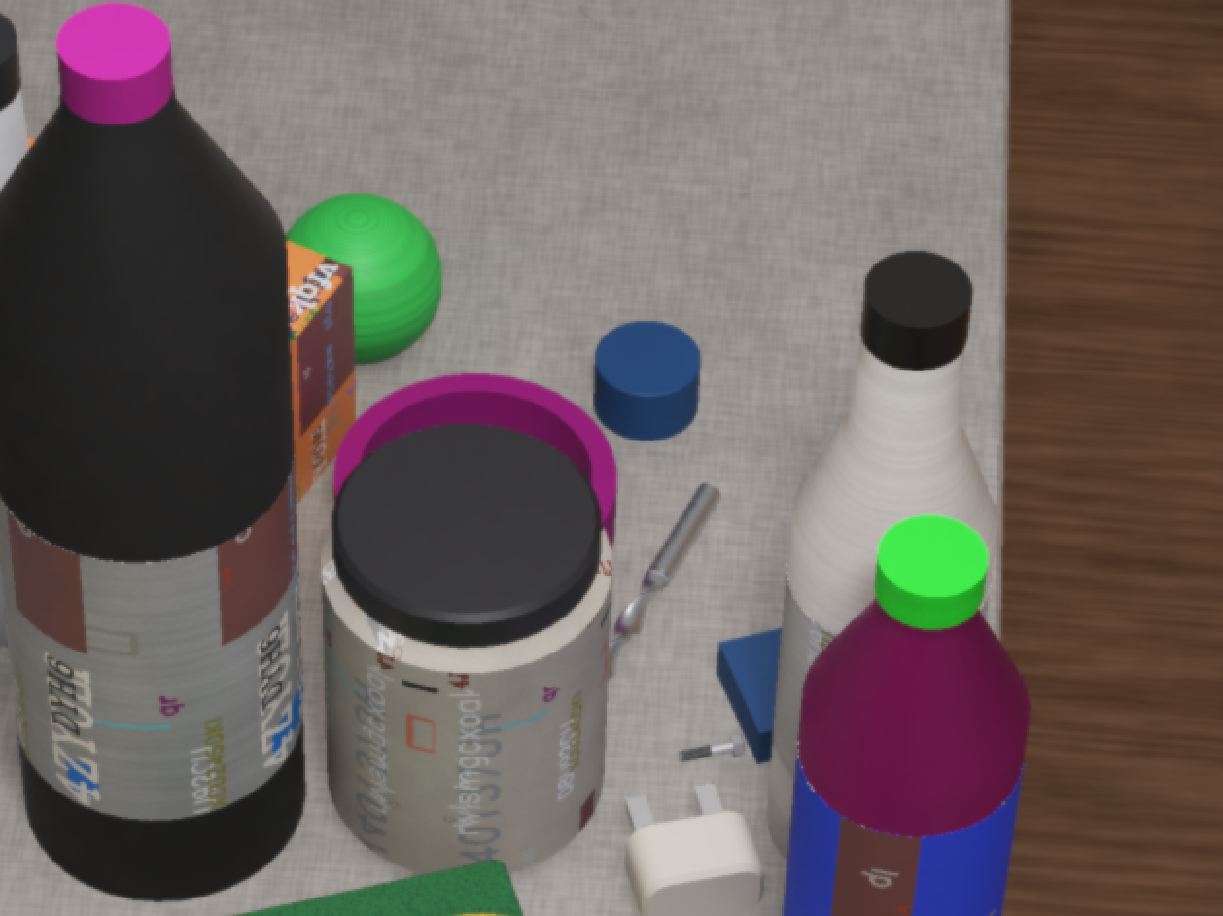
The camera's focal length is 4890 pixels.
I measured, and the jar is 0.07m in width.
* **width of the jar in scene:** 0.07m
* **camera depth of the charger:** 1.23m
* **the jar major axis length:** 0.11m
